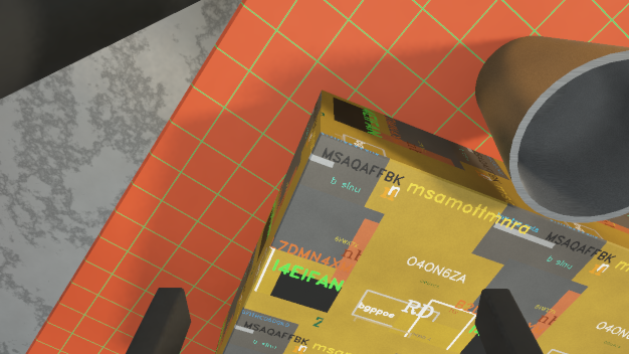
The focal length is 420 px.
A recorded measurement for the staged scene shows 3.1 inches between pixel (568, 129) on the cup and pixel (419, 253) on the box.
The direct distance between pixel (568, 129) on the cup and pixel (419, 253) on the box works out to 3.1 inches.
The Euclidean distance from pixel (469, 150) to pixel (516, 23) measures 2.2 inches.
